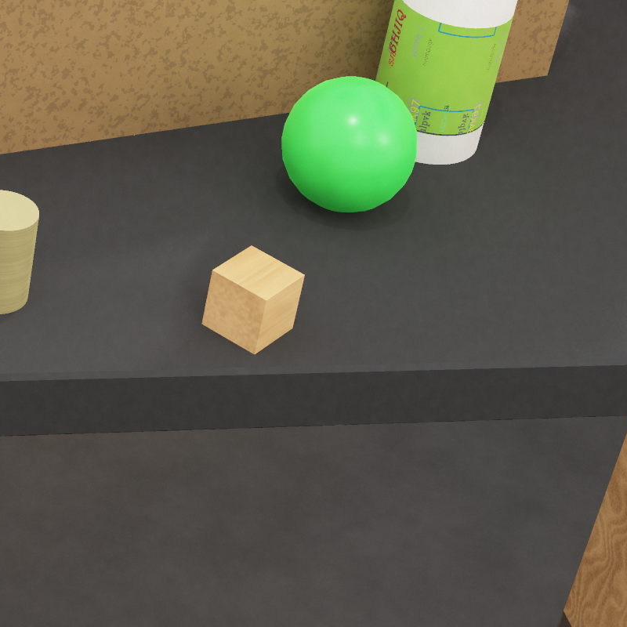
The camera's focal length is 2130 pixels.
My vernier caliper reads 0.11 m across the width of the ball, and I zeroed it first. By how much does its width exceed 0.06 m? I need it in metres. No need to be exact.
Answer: 0.05 m
